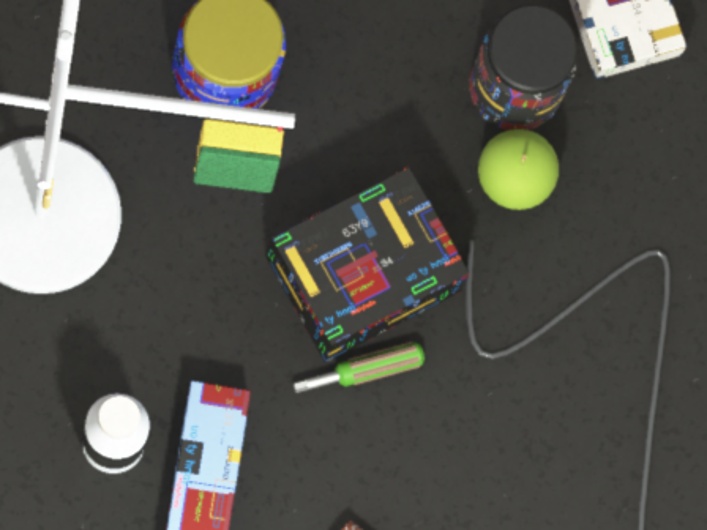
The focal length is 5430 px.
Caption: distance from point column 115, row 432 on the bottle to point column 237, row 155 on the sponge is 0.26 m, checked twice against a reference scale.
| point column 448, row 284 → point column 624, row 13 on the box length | 0.23 m |
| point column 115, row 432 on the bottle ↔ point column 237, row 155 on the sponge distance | 0.26 m |
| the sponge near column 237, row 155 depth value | 3.29 m |
